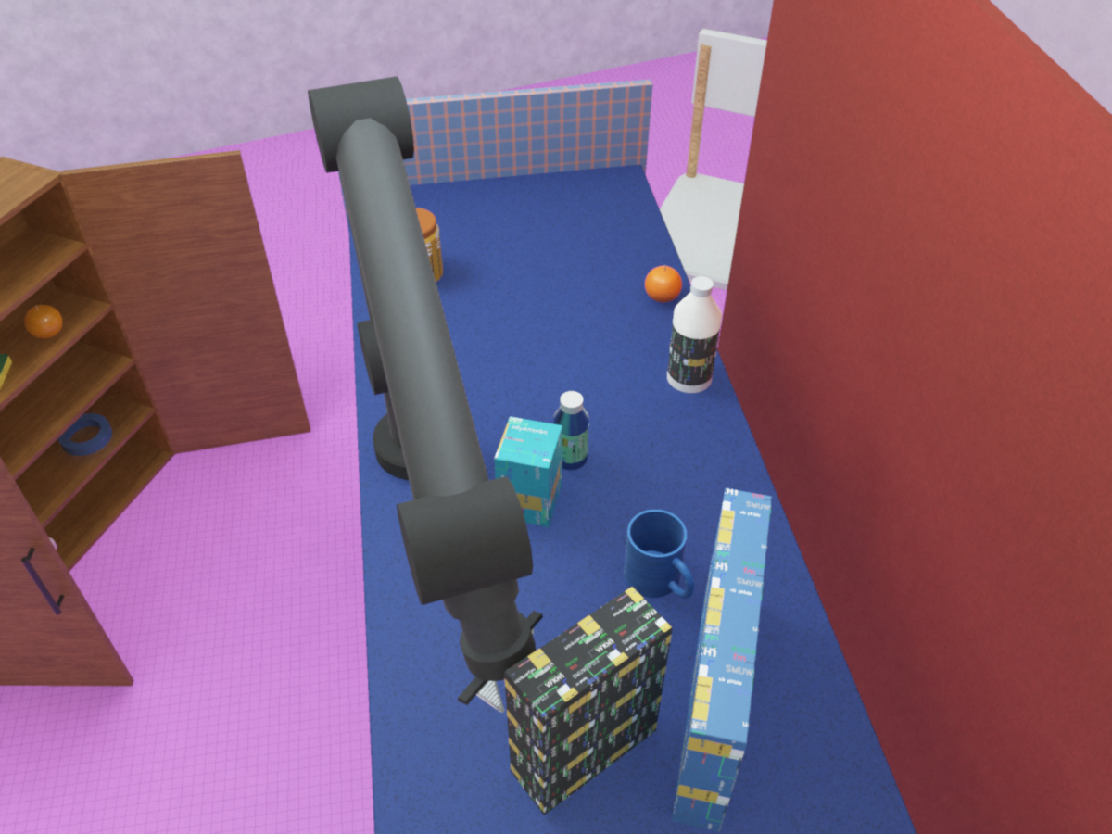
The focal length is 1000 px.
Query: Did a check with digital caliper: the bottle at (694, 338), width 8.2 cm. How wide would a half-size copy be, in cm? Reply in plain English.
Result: Going by the figure you gave, it's 4.1cm.
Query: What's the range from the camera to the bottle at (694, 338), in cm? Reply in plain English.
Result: That's 181.8cm.
